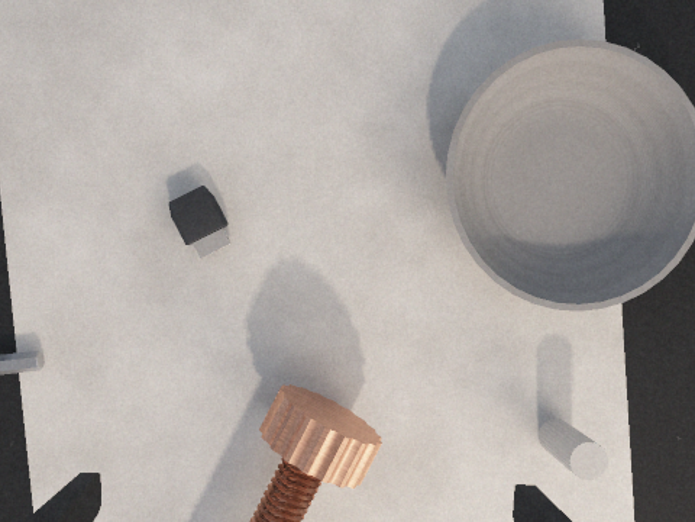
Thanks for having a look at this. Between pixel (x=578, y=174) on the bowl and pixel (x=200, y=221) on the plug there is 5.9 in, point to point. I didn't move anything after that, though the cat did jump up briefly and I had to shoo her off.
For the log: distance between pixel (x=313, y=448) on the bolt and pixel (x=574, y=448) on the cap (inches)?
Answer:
3.8 in
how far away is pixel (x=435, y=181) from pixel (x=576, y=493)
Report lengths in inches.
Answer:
5.6 in
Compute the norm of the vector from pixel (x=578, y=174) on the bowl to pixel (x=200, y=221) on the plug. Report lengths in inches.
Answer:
5.9 in
